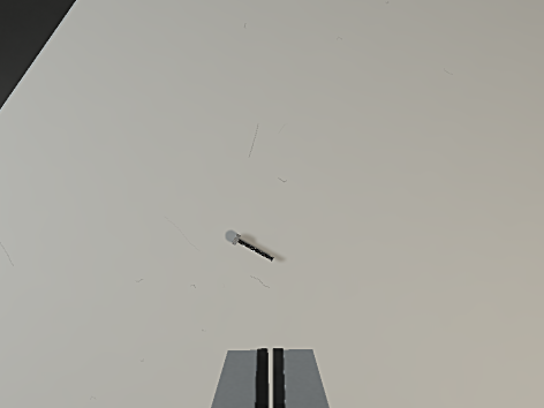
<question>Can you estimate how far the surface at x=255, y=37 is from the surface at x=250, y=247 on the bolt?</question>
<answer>13.1 centimeters</answer>
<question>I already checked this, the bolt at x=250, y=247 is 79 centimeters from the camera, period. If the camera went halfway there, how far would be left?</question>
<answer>39.5 centimeters</answer>
